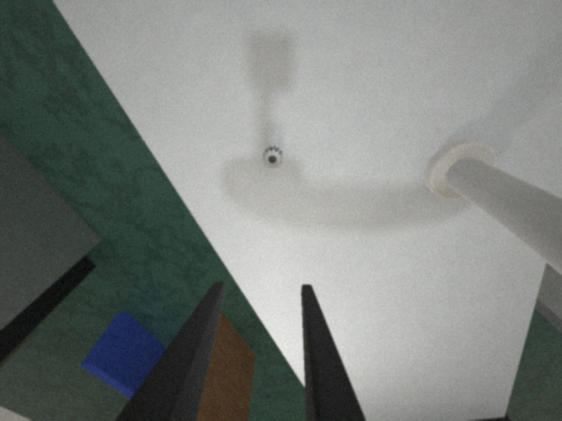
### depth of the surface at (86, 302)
Around 182.3 cm

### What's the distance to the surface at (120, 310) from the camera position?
Around 186.9 cm

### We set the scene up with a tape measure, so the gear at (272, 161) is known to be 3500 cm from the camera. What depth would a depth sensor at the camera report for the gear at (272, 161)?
About 34.7 cm, going by the photo. Is 3500 cm a typo?

